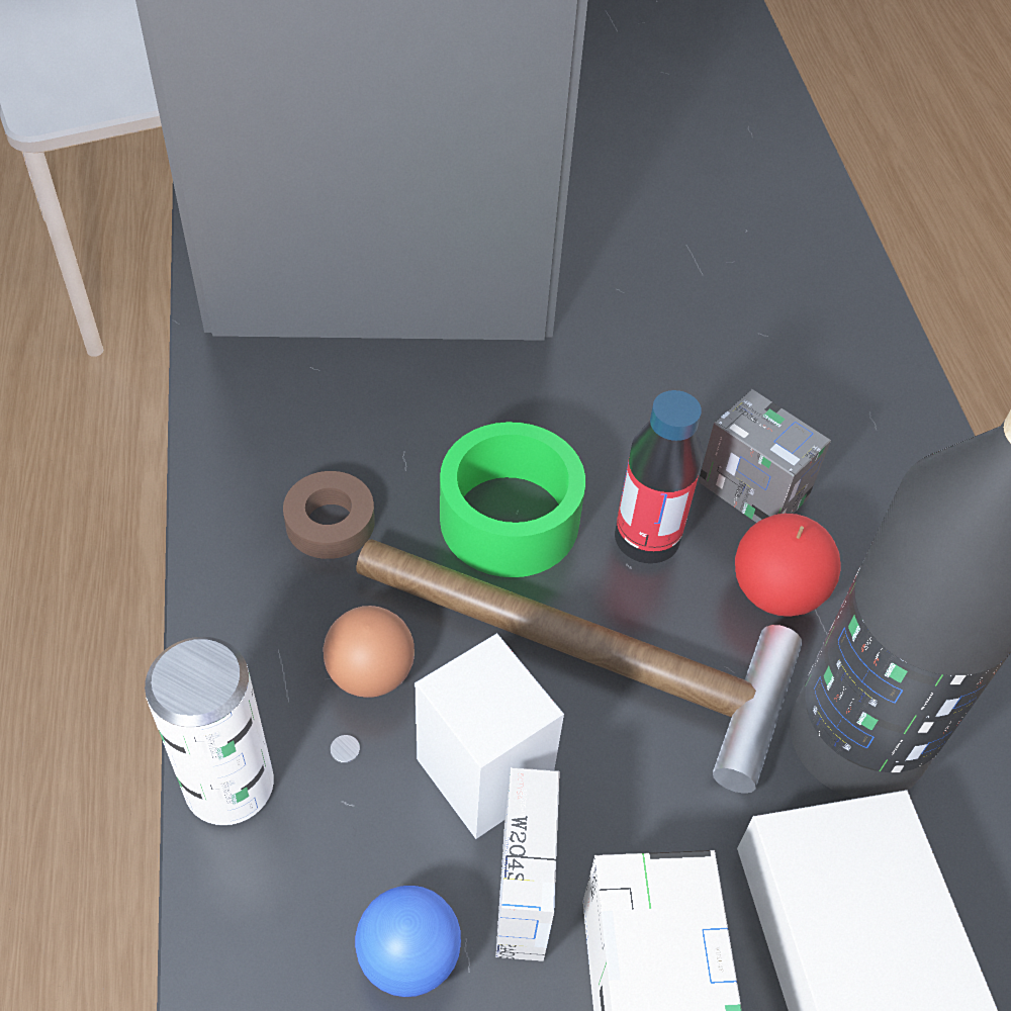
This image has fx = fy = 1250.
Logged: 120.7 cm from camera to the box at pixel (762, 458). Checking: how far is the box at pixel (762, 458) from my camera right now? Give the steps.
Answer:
Distance from the camera = 120.7 cm (your figure)
Answer: 120.7 cm
